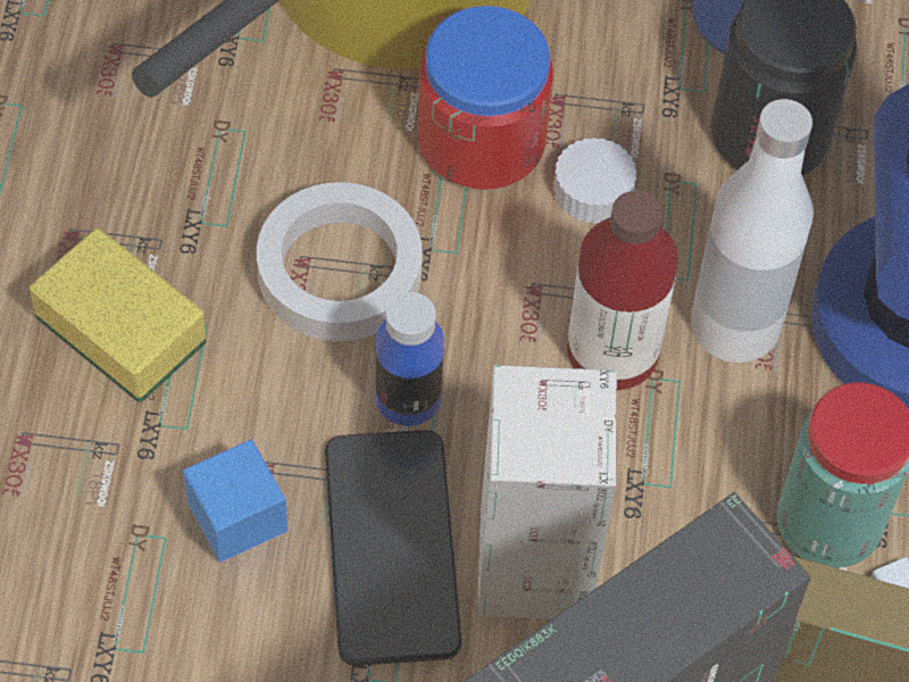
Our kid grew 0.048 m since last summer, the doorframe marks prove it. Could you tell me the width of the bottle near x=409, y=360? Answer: 0.04 m, roughly.
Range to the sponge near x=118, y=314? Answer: It's 1.6 m away.
